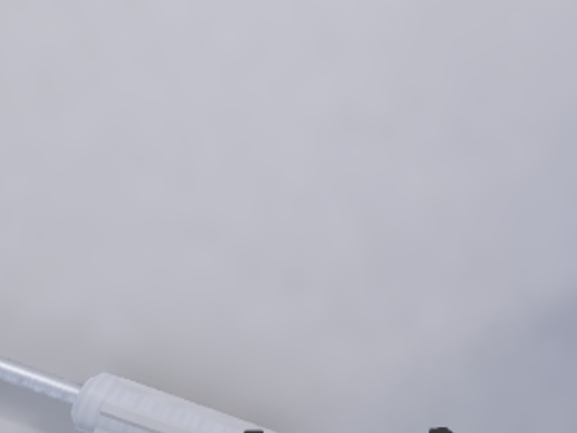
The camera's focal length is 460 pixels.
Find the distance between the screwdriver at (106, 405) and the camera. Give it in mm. ~148 mm
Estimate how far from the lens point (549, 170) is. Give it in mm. ~165 mm
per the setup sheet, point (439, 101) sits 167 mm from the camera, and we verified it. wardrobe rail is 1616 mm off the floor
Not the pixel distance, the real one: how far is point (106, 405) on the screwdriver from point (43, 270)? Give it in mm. ~56 mm
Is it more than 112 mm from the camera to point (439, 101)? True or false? true
